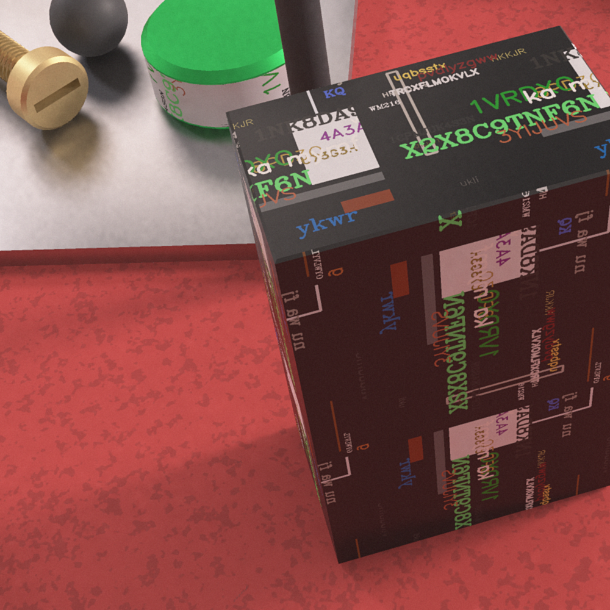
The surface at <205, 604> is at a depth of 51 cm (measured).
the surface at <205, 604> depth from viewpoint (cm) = 51
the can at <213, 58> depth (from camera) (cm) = 67.3
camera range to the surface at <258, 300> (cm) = 62.3
